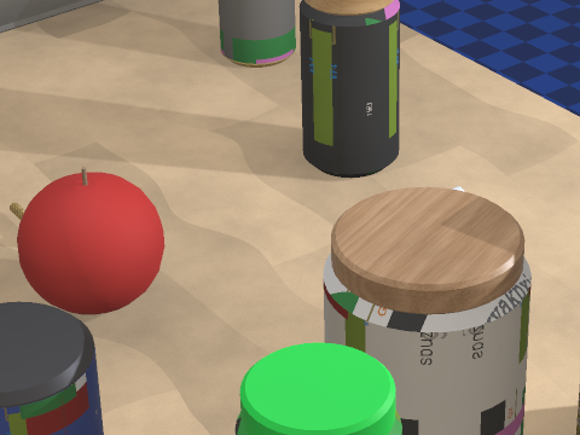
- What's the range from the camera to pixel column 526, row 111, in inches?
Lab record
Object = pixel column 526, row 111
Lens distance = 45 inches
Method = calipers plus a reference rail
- 45 inches.
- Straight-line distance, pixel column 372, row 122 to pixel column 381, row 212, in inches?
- 11.7 inches.
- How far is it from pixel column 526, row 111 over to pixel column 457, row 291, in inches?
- 17.8 inches.
